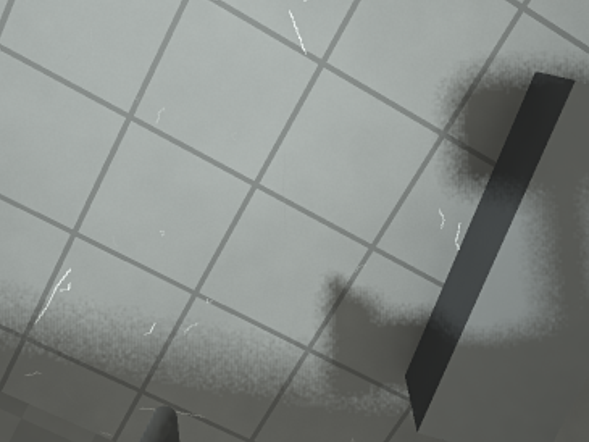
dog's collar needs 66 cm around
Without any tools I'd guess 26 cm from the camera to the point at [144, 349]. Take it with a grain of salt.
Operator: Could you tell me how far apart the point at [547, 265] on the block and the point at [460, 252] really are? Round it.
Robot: 4 cm
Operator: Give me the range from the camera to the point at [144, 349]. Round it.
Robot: 23 cm
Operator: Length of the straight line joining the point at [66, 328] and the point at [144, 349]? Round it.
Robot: 3 cm
